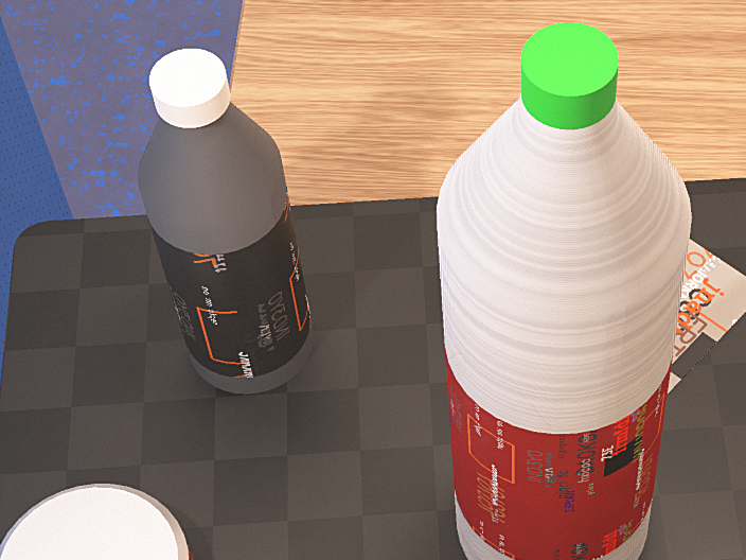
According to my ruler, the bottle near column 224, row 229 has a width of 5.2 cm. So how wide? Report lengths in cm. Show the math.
True size = 5.2 cm (your figure)
No estimate is needed, so the answer is 5.2 cm.
